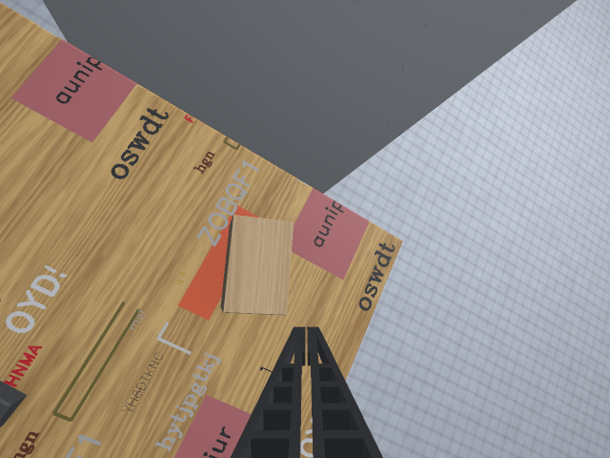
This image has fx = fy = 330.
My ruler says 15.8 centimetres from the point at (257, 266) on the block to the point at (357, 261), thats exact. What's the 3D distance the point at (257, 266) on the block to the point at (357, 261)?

15.8 centimetres

